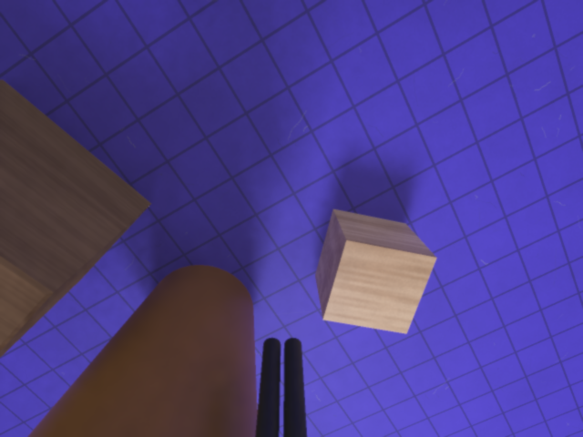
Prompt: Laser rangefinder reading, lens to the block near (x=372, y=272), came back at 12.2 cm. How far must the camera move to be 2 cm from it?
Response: It works out to 10.2 cm.

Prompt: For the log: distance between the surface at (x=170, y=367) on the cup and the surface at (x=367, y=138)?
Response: 10.3 cm

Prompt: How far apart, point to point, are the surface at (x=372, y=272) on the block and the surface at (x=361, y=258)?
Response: I get 0.7 cm.

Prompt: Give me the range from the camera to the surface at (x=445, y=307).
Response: It's 16.6 cm away.

